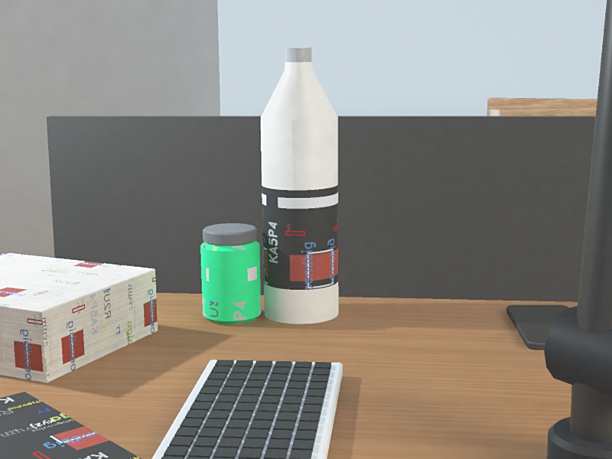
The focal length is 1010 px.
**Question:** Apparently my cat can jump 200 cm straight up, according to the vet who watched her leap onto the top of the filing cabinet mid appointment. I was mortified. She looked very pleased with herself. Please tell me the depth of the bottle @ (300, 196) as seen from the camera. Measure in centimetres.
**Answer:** 112.8 cm.

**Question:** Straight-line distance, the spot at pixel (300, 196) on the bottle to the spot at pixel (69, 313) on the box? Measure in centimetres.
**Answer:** 29 cm.

